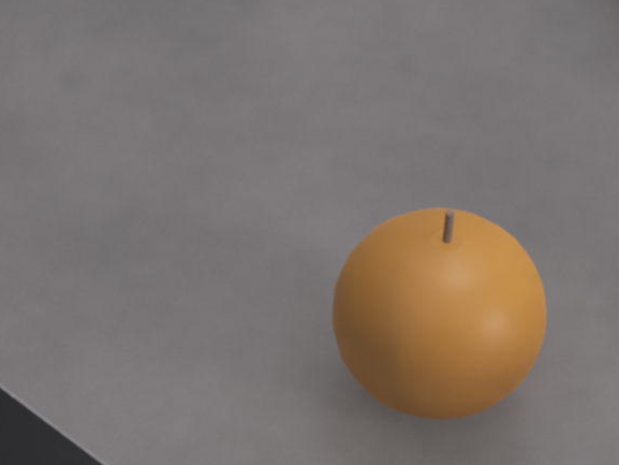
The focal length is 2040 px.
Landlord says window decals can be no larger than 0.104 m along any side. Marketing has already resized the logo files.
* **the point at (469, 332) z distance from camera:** 0.548 m
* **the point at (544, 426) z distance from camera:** 0.584 m
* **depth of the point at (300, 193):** 0.655 m
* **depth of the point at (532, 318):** 0.56 m
